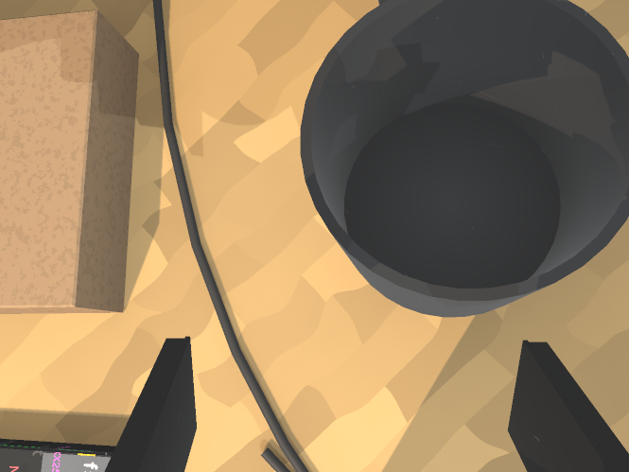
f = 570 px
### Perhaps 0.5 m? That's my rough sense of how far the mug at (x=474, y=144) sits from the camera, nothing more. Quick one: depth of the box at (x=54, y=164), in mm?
Looks like 212 mm.

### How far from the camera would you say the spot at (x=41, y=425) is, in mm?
232 mm.

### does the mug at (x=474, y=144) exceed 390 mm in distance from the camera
no

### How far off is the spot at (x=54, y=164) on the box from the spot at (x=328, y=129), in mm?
That's roughly 108 mm.

